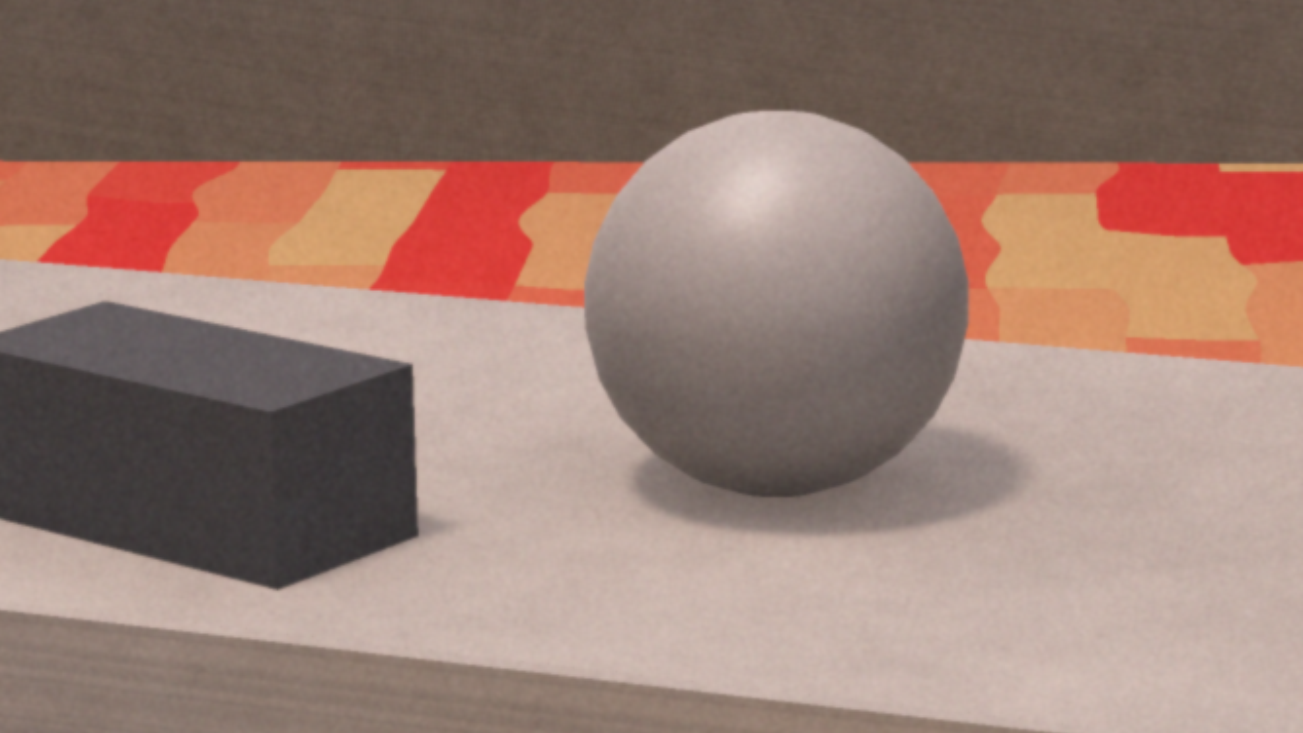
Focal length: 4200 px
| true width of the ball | 0.06 meters |
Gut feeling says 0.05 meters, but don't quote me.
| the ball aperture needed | 0.06 meters |
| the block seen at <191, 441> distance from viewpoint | 0.69 meters |
